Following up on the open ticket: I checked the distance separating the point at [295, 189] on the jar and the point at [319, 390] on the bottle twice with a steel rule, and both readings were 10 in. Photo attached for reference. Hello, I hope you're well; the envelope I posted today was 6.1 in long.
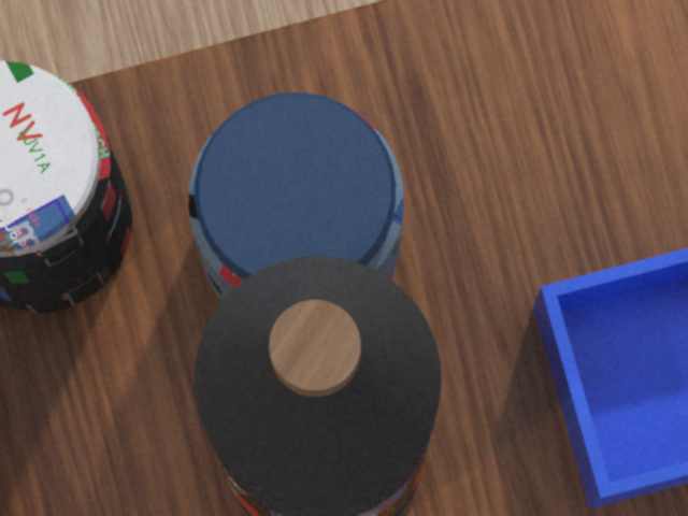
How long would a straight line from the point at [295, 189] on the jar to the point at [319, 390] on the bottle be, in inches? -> 10 in.
